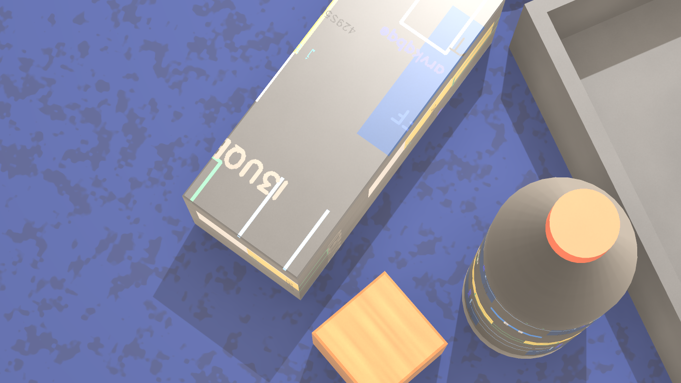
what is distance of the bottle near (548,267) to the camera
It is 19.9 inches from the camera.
19.9 inches
